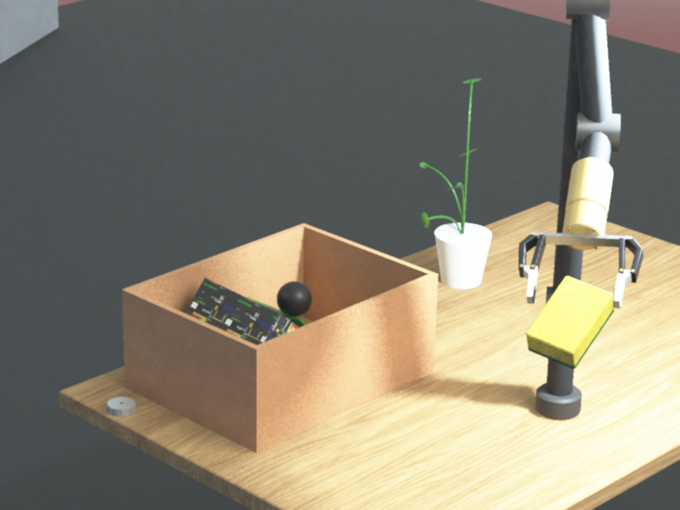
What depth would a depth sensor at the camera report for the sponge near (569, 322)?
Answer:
8.1 ft
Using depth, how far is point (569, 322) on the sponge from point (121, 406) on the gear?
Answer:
2.7 ft
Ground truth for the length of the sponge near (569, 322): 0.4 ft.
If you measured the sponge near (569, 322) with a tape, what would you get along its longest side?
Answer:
0.4 ft
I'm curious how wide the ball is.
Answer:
0.2 ft
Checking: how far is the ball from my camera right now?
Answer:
10.7 ft
